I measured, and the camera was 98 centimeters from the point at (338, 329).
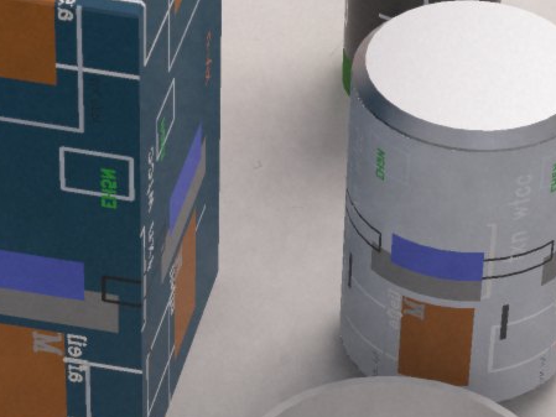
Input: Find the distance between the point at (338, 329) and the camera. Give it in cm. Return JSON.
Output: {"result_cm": 98}
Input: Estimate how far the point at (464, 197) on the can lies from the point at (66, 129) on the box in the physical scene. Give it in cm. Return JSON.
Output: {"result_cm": 12.4}
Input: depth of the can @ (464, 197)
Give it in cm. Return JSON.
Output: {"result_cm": 89.3}
